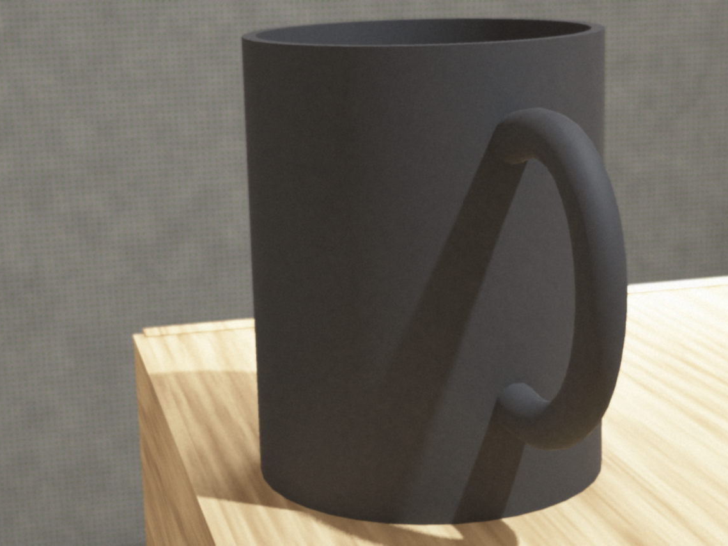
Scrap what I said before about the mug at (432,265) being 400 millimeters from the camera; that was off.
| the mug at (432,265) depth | 314 millimeters |
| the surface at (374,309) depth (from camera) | 318 millimeters |
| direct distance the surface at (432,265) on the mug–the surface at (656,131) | 2795 millimeters |
